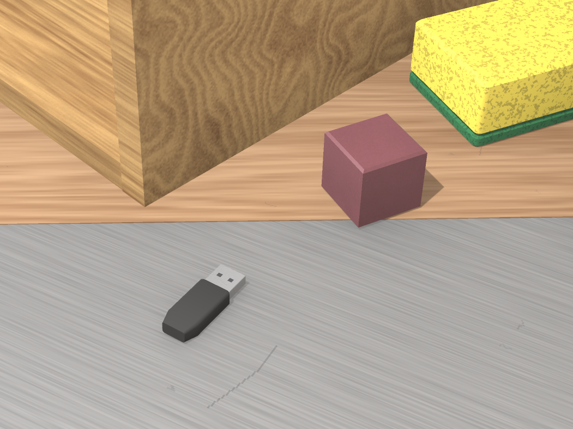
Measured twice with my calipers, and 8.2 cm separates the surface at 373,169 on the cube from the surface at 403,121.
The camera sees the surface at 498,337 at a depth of 44.1 cm.
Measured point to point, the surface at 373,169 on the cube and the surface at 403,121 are 8.2 cm apart.
